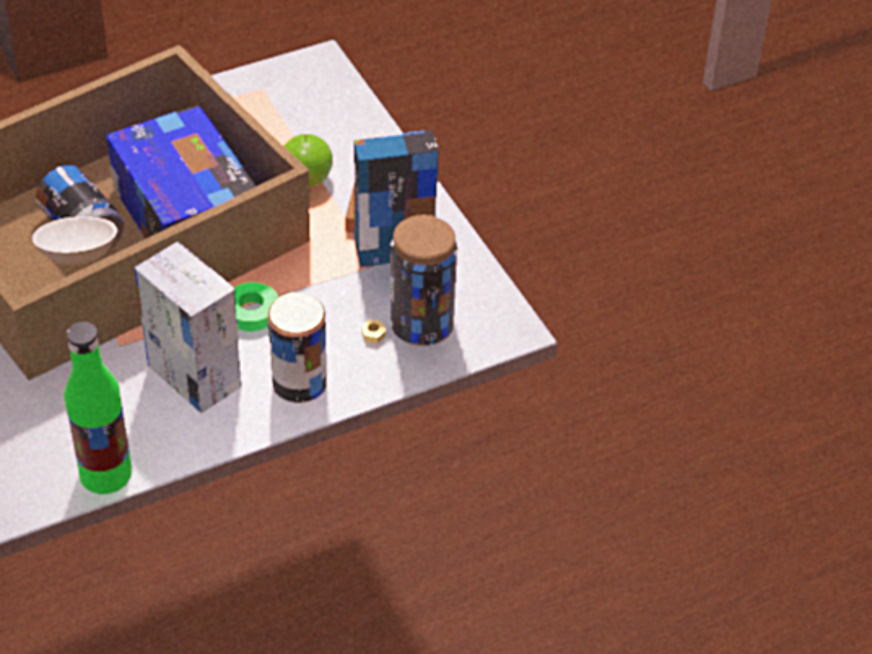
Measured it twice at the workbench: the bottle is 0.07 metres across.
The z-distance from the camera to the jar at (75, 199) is 2.65 metres.
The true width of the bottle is 0.07 metres.
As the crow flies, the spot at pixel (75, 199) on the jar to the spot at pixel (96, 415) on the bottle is 0.49 metres.
